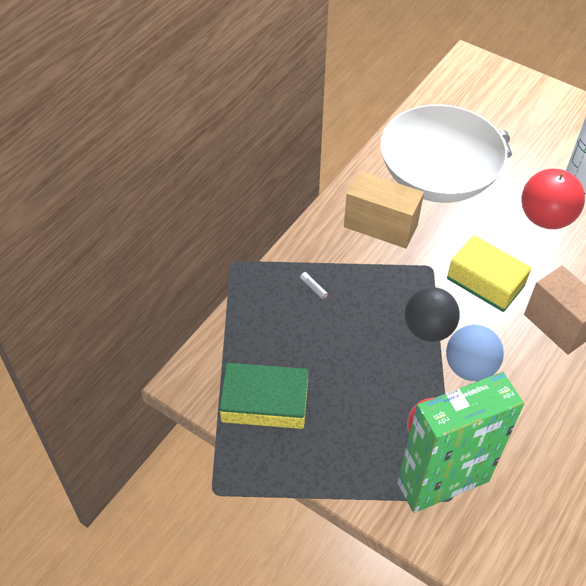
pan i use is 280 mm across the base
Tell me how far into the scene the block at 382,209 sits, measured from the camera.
1136 mm

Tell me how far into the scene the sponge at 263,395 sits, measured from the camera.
1000 mm

